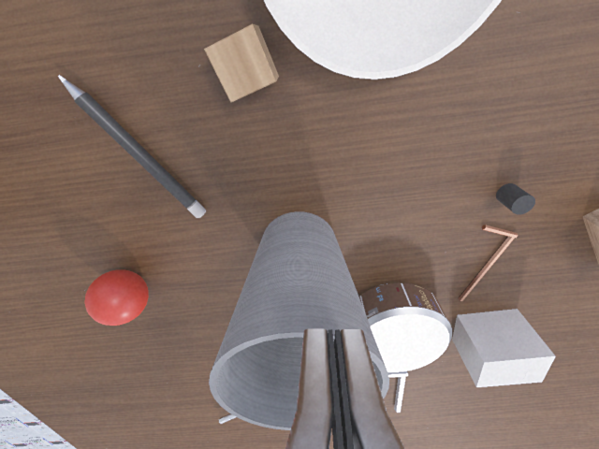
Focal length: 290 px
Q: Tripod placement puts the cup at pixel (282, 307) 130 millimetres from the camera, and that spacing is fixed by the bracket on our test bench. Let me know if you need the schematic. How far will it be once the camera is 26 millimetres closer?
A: 104 millimetres.
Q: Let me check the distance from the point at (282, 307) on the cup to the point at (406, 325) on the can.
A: 151 millimetres.
